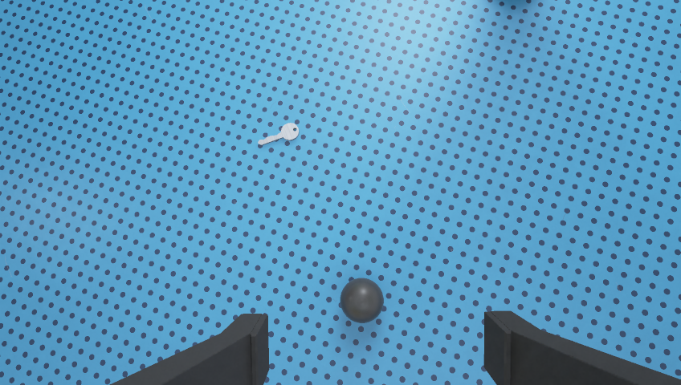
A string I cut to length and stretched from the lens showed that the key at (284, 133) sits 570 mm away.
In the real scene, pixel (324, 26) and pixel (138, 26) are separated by 312 mm, point to point.
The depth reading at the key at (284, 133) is 570 mm.
